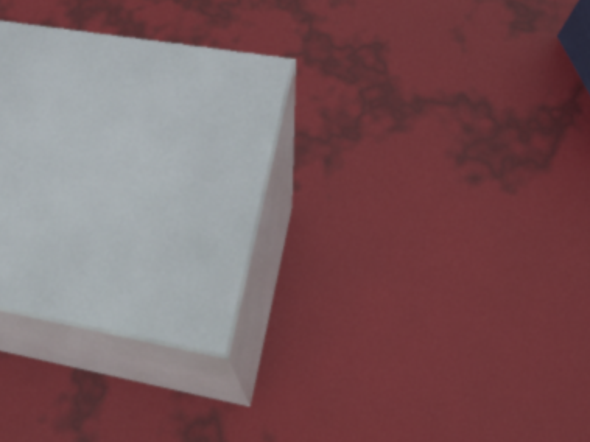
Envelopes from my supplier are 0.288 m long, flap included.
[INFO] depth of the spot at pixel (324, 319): 0.219 m
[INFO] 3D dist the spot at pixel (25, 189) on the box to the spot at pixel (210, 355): 0.057 m
